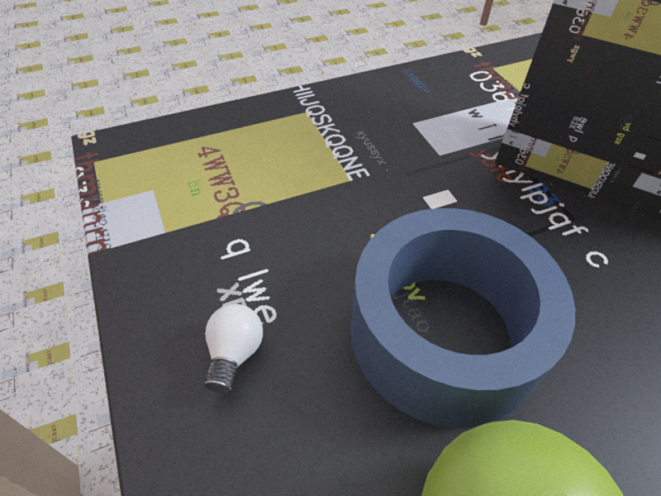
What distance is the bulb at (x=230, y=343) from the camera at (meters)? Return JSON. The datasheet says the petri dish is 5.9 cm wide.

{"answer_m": 0.249}

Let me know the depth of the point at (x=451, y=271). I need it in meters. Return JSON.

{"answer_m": 0.299}

